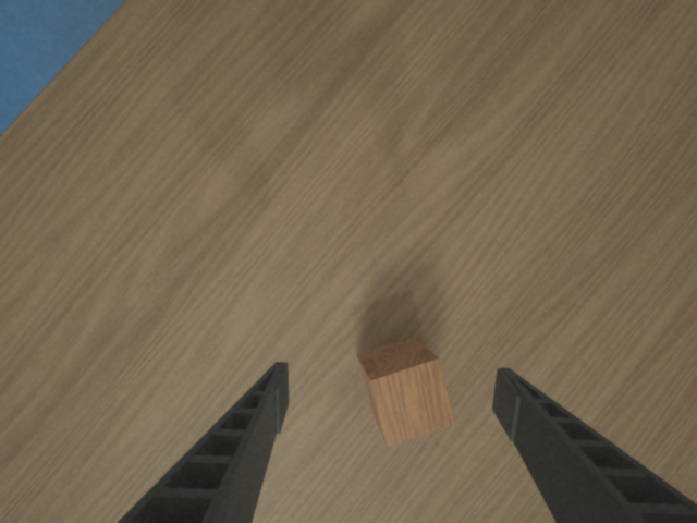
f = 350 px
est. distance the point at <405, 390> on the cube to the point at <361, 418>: 2 inches
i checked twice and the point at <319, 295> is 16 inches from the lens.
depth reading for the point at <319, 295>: 16 inches
